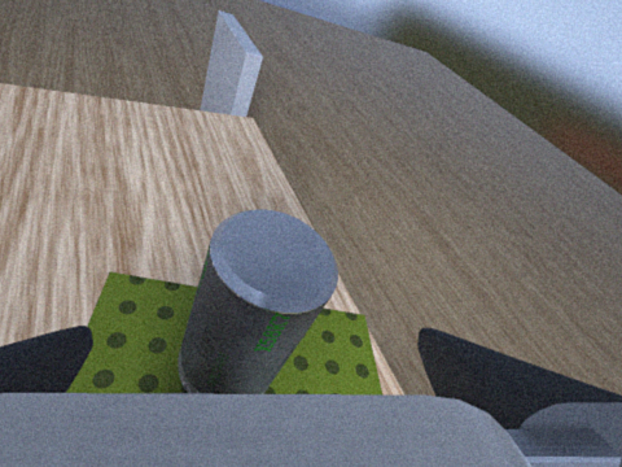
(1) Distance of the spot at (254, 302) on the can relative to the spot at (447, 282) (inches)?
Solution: 62
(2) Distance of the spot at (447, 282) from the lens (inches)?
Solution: 62.7
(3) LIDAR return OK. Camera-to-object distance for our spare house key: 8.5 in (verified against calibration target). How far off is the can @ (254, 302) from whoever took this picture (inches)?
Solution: 6
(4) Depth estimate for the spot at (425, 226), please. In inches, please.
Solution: 73.3
